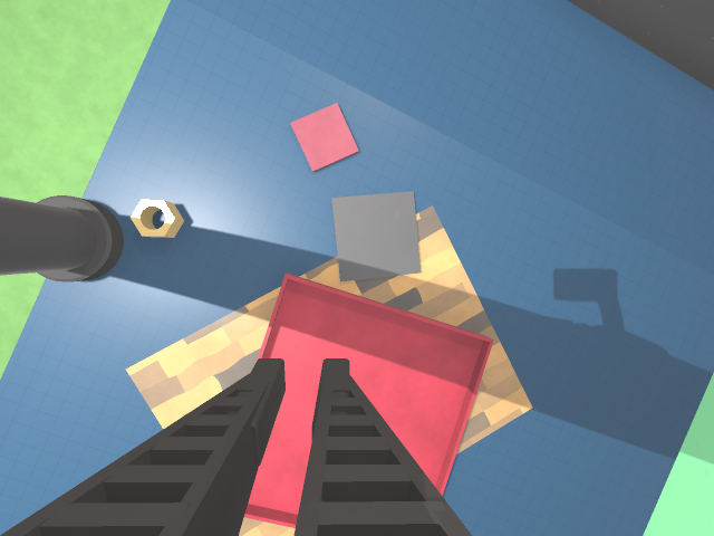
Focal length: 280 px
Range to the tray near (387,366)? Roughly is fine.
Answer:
14 inches
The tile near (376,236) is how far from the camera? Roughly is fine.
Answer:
13 inches
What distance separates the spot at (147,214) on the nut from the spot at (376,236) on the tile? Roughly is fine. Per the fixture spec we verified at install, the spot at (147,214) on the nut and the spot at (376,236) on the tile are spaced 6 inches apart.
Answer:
6 inches
